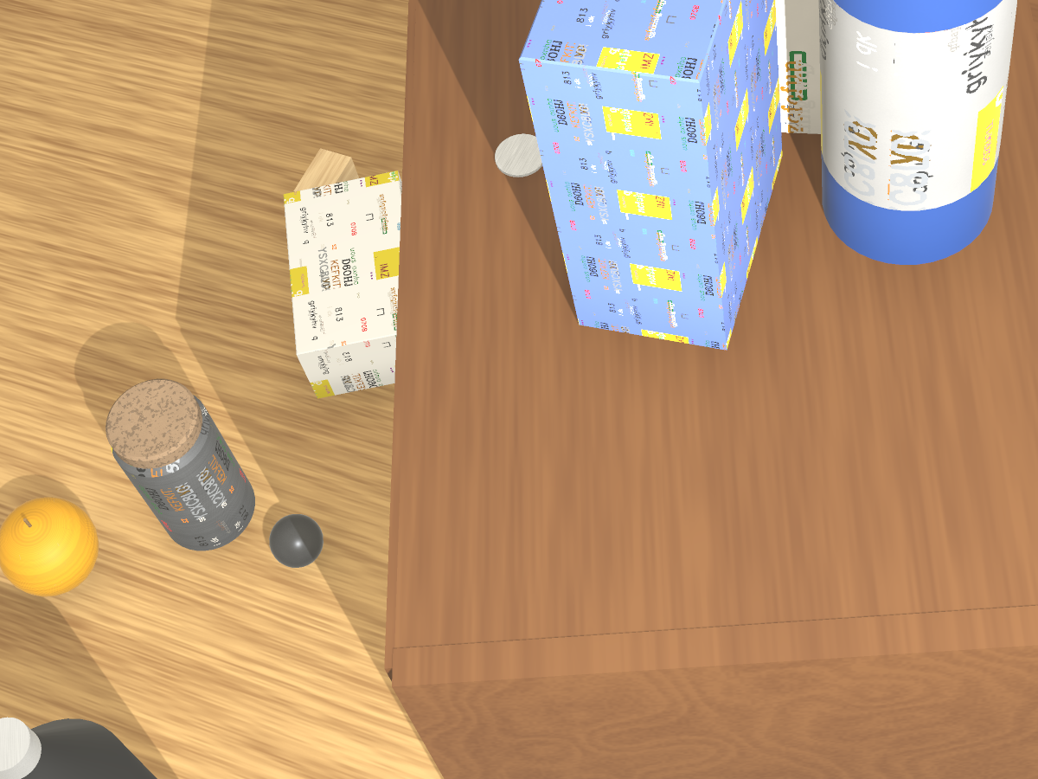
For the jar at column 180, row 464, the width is 70 millimeters.
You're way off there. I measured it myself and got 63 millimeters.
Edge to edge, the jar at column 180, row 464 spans 63 millimeters.
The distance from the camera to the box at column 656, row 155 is 610 millimeters.
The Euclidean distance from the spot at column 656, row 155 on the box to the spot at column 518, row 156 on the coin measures 169 millimeters.
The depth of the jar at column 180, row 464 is 1127 millimeters.
